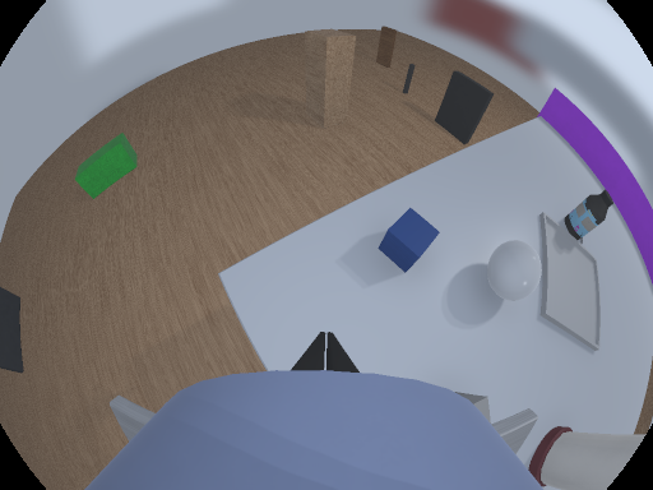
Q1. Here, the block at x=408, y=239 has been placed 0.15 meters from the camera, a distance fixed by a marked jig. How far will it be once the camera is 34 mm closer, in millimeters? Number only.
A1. 116

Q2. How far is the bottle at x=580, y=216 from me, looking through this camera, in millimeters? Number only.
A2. 175

